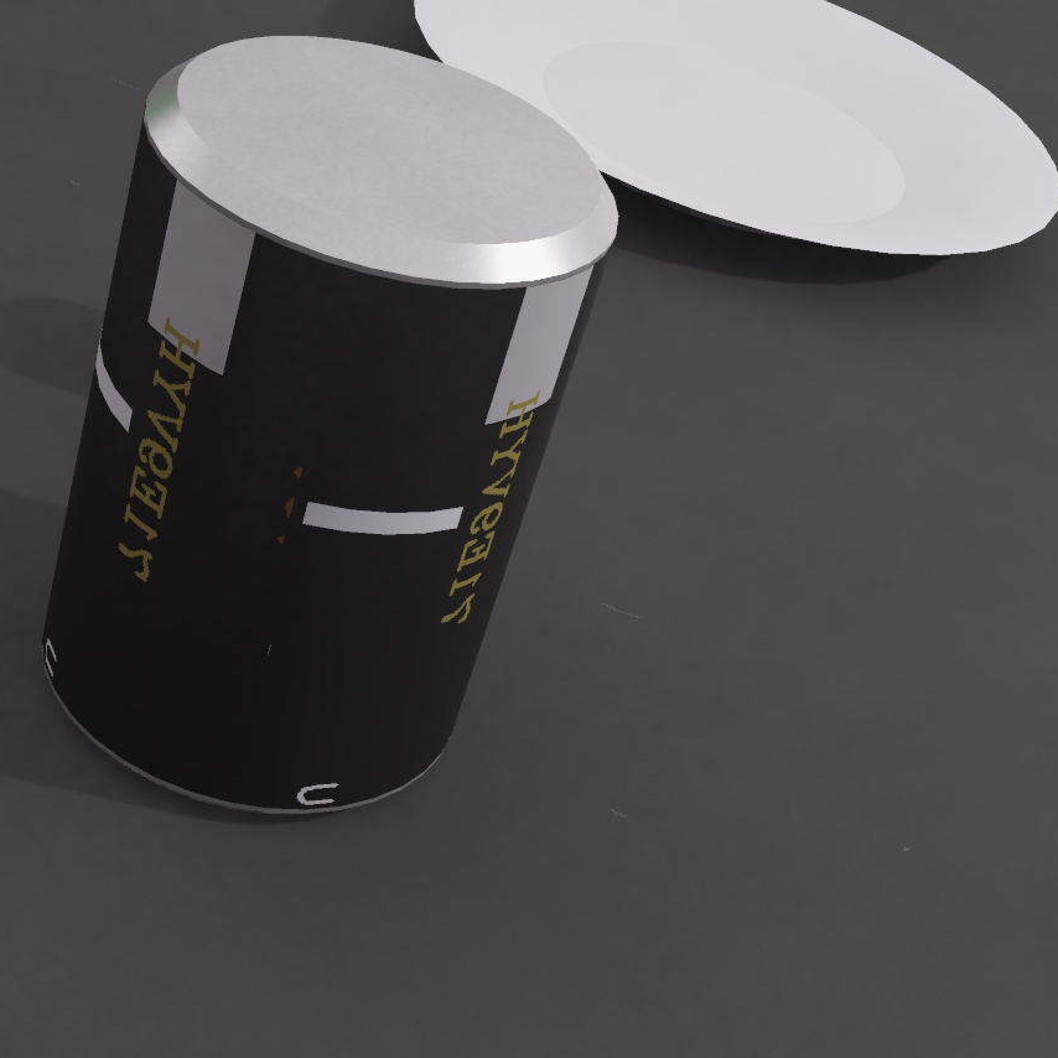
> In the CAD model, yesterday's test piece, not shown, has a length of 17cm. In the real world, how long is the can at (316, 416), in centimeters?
12.6
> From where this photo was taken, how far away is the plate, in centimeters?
68.2
